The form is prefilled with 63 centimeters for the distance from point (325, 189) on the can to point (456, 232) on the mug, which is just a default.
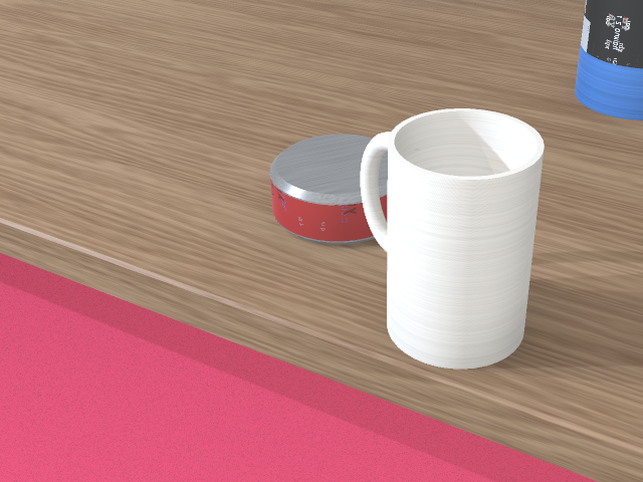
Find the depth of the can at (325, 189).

about 54.7 centimeters

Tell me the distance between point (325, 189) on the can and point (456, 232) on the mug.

about 14.2 centimeters

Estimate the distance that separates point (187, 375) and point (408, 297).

about 133.1 centimeters

